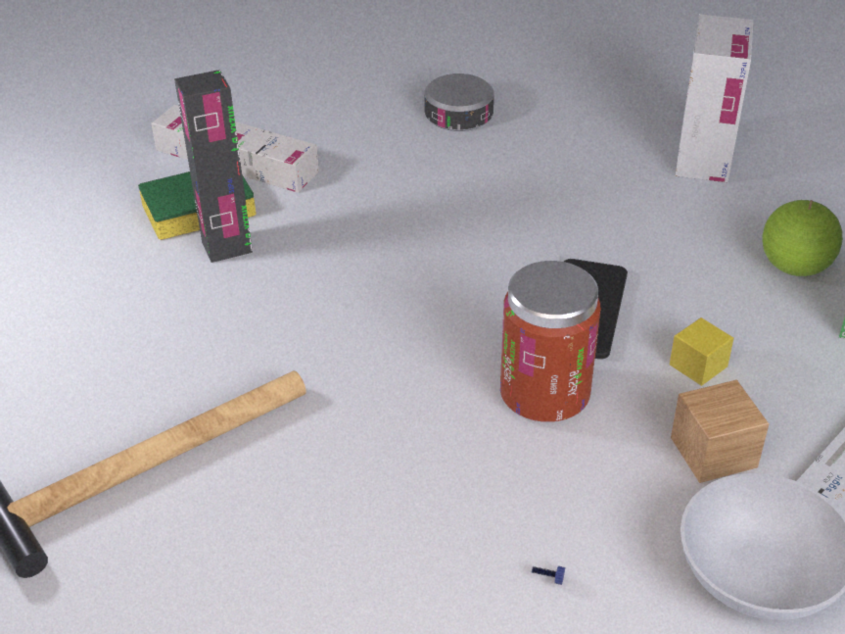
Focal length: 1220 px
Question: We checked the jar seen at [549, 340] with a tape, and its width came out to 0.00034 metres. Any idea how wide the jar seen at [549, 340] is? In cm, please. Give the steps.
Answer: 0.00034 metres can't be right, so I'll go by the picture.
Depth ~ 107.2 cm
Opposite edges: (503, 339), (596, 343)
Size in the image = sqrt((596 - 503)**2 + (343 - 339)**2) = 93 px
True size = depth * size in the image / focal length = 107.2 * 93 / 1220 = 8.2 cm
